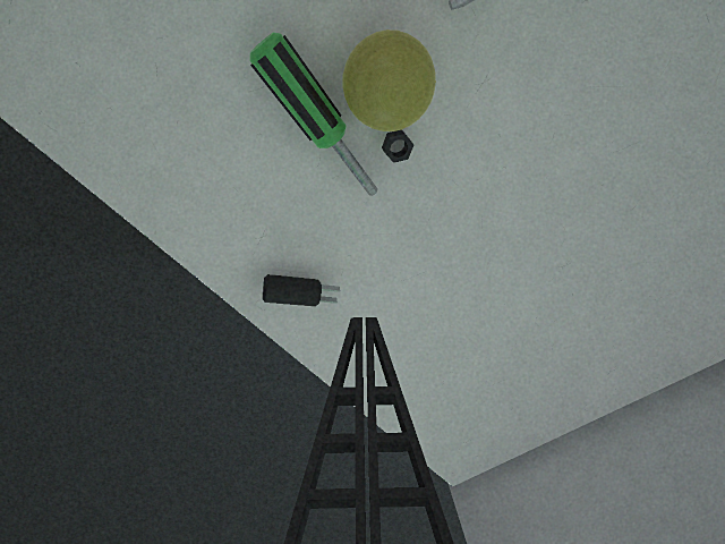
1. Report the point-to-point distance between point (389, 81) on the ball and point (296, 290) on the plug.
18.2 cm
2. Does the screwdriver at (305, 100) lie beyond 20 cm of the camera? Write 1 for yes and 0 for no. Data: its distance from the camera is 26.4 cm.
1
